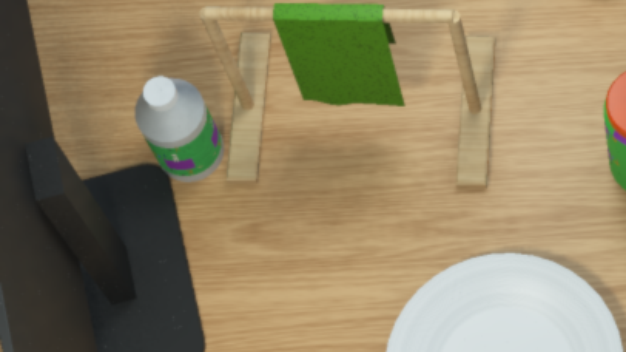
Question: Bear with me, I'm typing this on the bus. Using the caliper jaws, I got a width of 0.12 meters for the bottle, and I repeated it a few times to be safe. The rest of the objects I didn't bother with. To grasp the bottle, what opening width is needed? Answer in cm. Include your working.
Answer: Real span = 12.0 cm (from the question)
There's nothing to calculate: the width is 12.0 cm.
